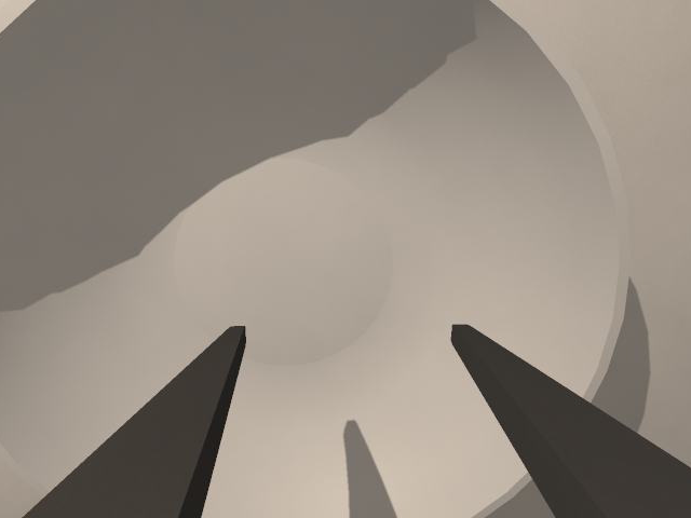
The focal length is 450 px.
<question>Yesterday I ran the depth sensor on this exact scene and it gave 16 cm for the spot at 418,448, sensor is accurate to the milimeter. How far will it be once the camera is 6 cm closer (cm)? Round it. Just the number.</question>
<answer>10</answer>
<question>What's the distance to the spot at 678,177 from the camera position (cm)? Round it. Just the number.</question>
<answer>16</answer>
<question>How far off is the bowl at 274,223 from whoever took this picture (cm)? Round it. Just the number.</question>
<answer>15</answer>
